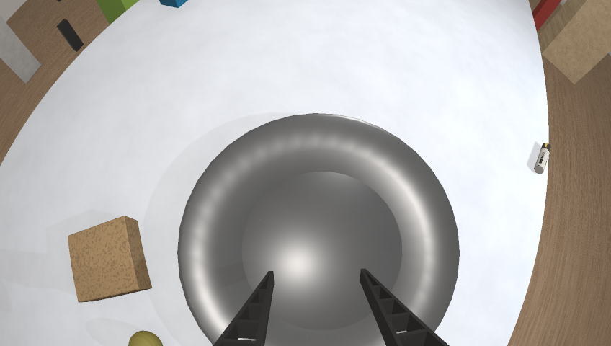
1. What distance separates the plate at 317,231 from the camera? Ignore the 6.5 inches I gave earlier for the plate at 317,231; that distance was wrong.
~8.2 inches
